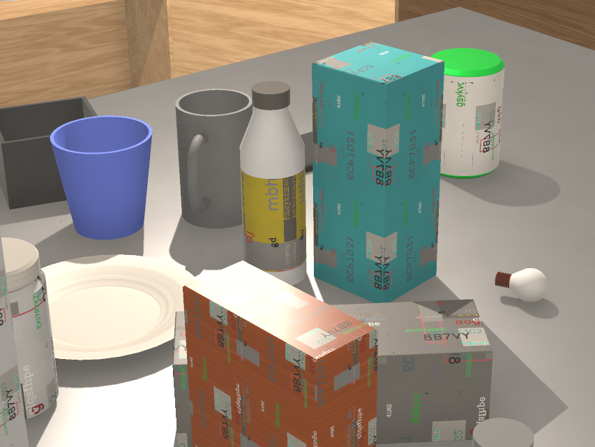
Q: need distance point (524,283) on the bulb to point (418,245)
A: Approx. 9 centimeters.
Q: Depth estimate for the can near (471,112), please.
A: Approx. 118.6 centimeters.
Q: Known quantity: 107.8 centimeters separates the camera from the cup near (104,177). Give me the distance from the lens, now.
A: 107.8 centimeters.
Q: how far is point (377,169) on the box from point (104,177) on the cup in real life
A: Approx. 25.6 centimeters.
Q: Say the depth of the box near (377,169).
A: Approx. 95.5 centimeters.
